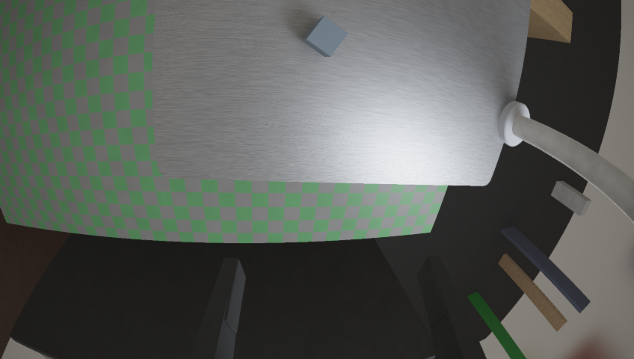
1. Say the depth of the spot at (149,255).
Approximately 57 centimetres.
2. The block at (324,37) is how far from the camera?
Approximately 25.9 centimetres.
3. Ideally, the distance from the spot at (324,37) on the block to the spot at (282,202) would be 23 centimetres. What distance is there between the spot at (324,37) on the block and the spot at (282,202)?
Approximately 23.8 centimetres.
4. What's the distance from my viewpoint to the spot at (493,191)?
Approximately 182 centimetres.
